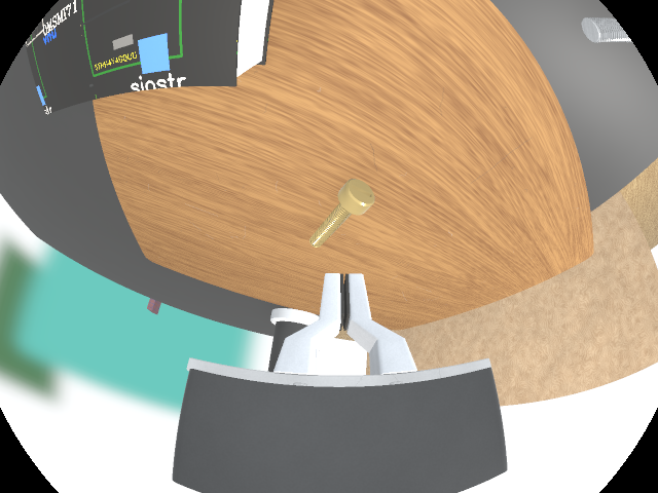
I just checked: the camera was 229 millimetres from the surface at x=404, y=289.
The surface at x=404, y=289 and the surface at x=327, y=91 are 203 millimetres apart.
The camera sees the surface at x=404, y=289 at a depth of 229 millimetres.
